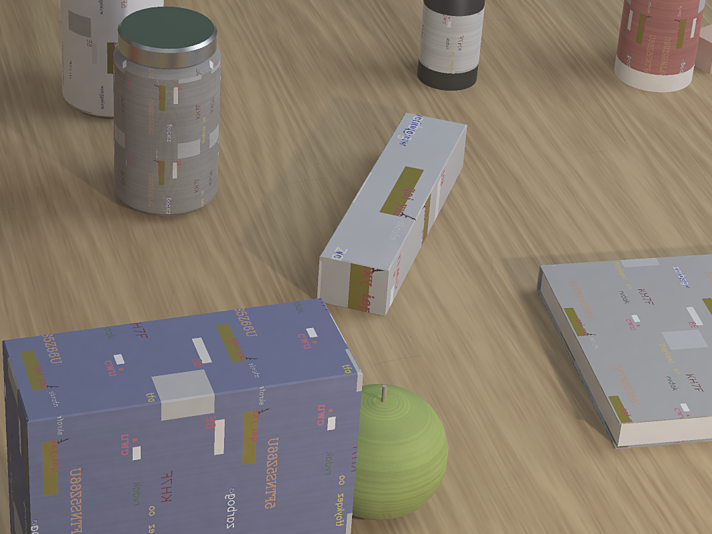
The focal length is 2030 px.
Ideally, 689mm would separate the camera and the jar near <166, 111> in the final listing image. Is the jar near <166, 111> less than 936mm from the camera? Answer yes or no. no
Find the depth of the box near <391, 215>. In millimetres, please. 1328
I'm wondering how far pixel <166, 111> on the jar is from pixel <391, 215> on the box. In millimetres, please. 162
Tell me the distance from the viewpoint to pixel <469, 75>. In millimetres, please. 1551
